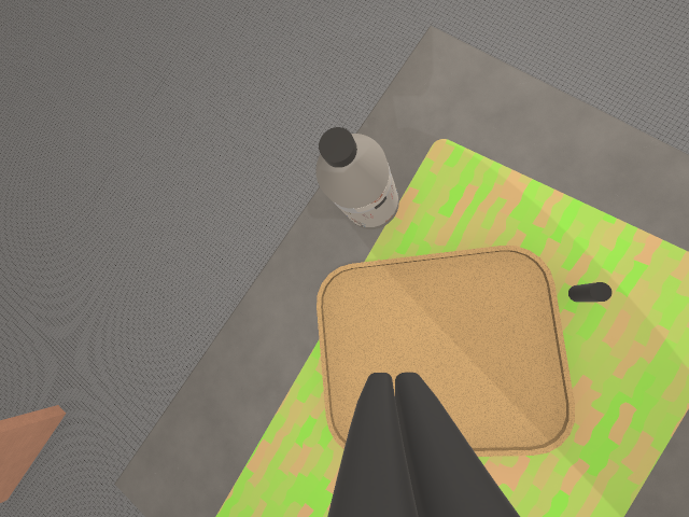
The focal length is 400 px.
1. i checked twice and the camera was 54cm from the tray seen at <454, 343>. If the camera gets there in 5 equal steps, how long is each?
10.8cm
